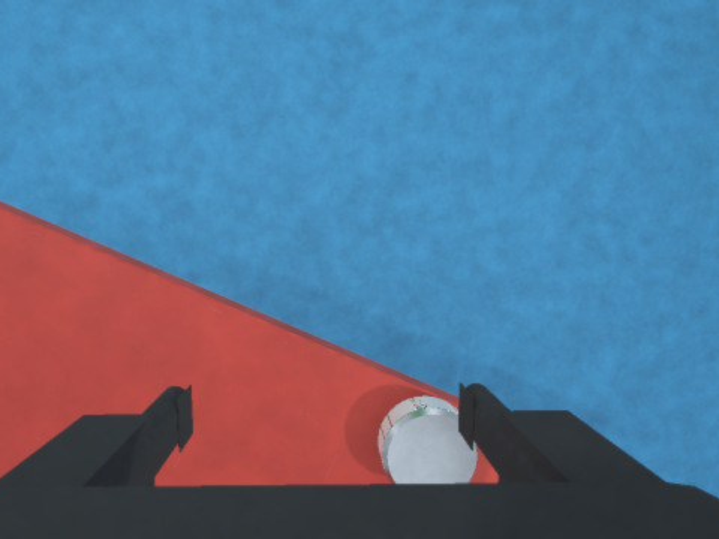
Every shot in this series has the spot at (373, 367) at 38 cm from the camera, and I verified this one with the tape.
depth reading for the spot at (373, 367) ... 38 cm.
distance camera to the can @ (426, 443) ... 35 cm.
